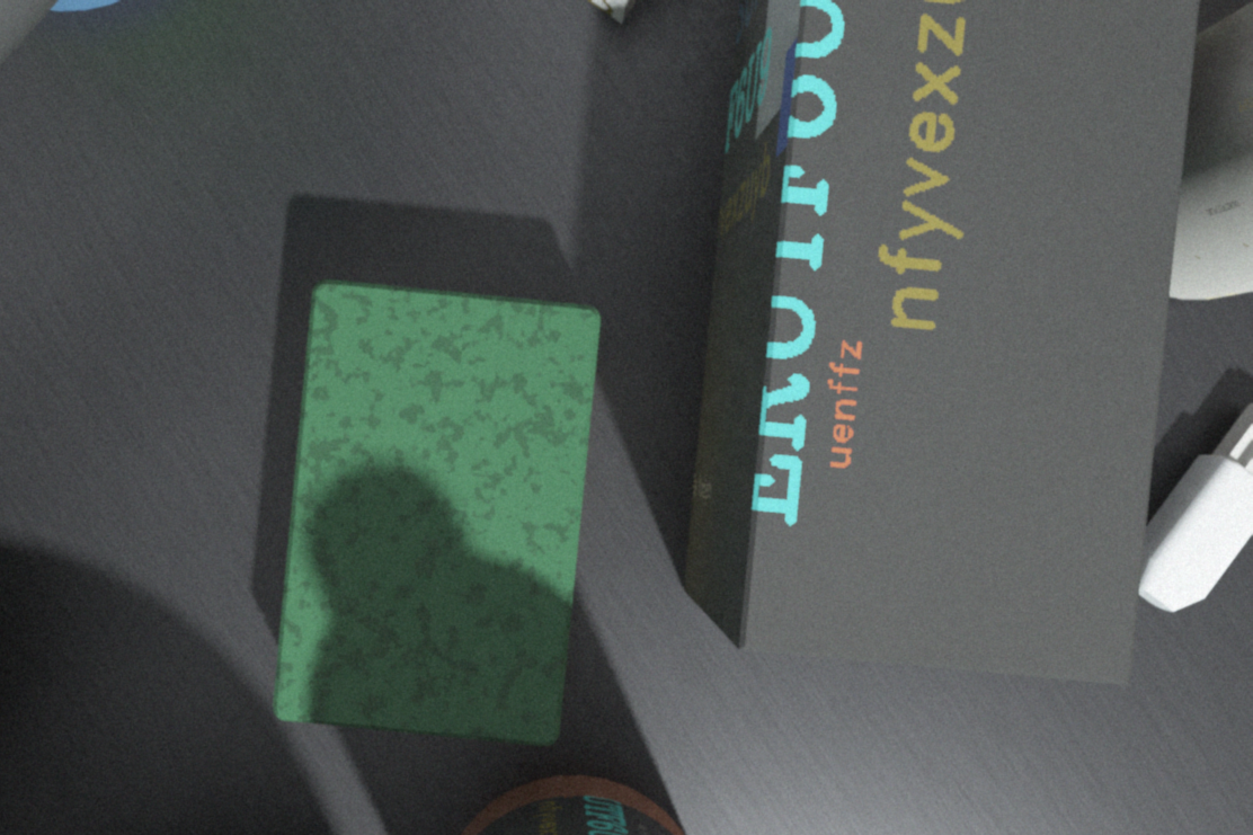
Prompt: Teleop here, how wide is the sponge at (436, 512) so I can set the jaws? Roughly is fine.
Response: 6 centimetres

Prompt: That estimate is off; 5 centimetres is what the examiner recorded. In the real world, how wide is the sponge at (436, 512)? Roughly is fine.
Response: 5 centimetres

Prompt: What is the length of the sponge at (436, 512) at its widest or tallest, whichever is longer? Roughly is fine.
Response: 8 centimetres

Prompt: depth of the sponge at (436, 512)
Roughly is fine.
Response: 21 centimetres

